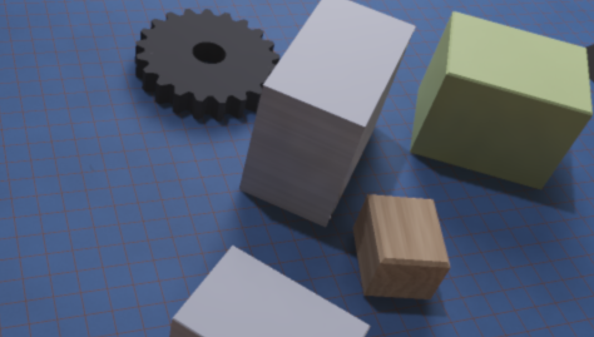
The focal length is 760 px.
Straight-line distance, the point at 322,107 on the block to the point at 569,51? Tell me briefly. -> Somewhere around 122 mm.
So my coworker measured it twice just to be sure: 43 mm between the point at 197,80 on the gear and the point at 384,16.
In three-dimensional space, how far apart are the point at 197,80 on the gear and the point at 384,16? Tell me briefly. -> 43 mm
